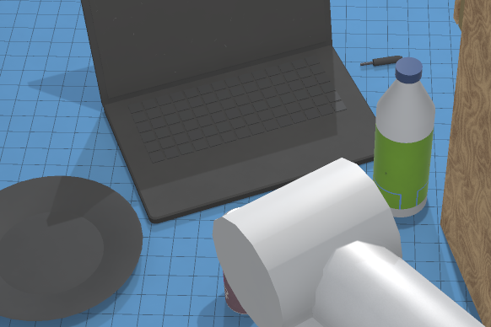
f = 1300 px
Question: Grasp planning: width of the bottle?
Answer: Approximately 0.07 meters.

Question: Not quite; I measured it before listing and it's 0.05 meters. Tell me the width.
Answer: 0.05 meters.

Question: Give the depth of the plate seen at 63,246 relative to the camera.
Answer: Approximately 1.19 meters.

